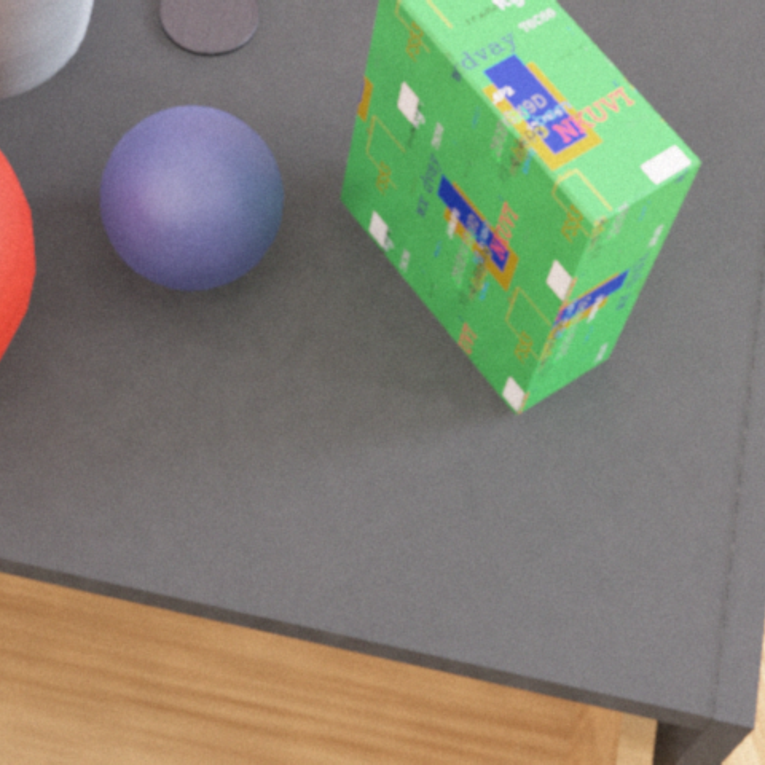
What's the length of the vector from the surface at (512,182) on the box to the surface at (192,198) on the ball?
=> Around 0.074 m.
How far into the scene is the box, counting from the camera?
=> About 0.425 m.
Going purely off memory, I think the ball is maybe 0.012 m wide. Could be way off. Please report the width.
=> Looks like 0.041 m.
